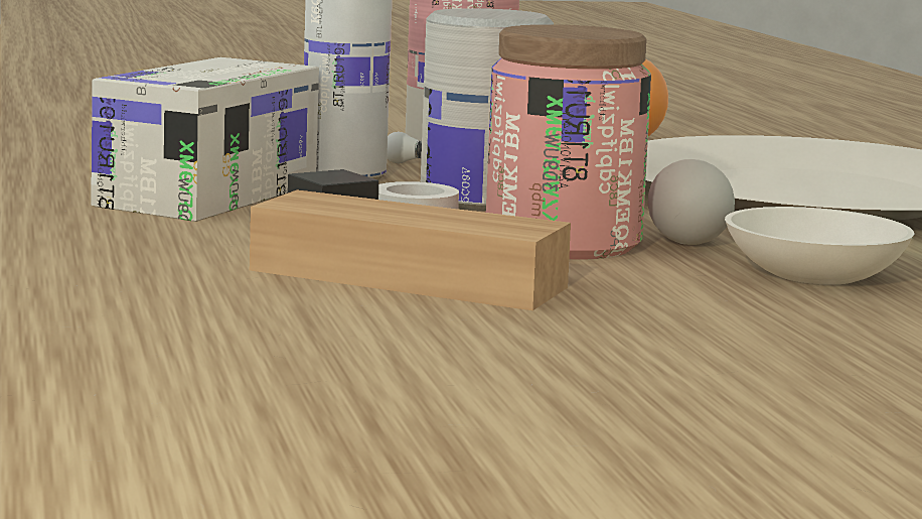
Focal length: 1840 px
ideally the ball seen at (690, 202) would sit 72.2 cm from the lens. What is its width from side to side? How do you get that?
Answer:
Depth ≈ 96.3 cm
Endpoints: (648, 202), (734, 202)
Size in the image = 734 − 648 = 86 px
Real size = depth × size in the image ÷ focal length = 96.3 × 86 ÷ 1840 = 4.5 cm
